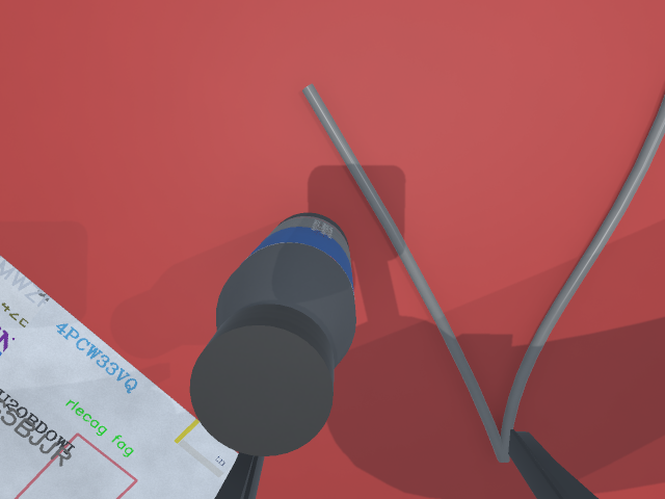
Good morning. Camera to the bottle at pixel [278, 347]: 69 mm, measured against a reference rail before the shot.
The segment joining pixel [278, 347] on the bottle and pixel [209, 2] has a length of 143 mm.
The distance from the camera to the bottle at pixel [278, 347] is 69 mm.
